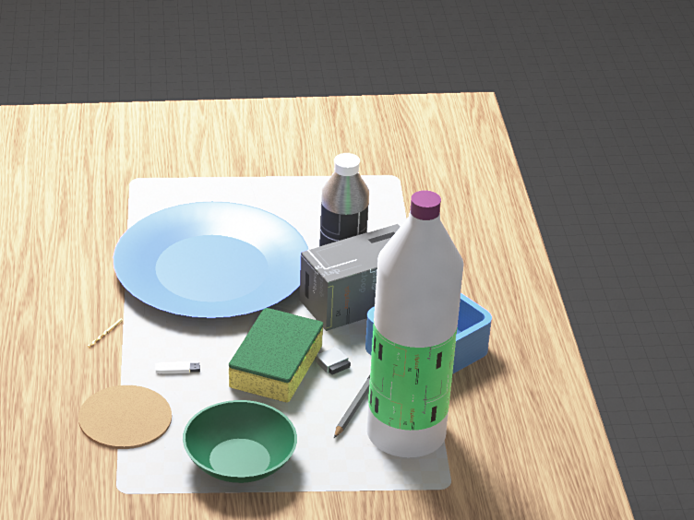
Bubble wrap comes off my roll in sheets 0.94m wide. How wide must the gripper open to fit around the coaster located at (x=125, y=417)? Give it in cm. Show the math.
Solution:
Depth: about 195.3 cm
Edge pixels: (78, 416), (171, 416)
Size in pixels = 171 - 78 = 93 px
Focal length: about 1740 px
True size = depth * size in pixels / focal length = 195.3 * 93 / 1740 = 10.4 cm
